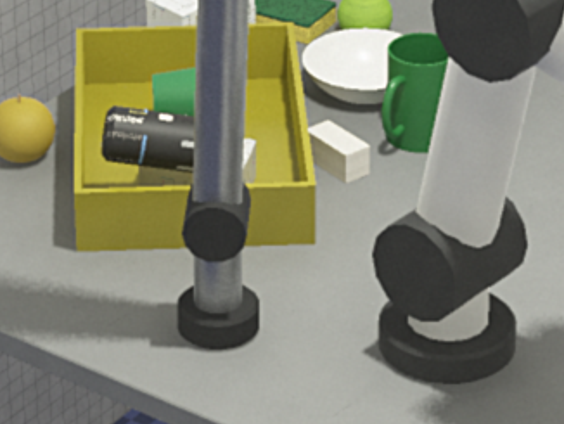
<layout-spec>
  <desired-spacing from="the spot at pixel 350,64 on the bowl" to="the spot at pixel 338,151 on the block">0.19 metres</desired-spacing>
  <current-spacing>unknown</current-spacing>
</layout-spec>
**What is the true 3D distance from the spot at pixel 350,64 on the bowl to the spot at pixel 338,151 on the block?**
0.26 metres

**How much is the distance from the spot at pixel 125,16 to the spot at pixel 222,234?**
1.22 metres

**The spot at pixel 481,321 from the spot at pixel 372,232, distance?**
0.27 metres

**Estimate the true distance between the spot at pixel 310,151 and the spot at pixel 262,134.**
0.19 metres

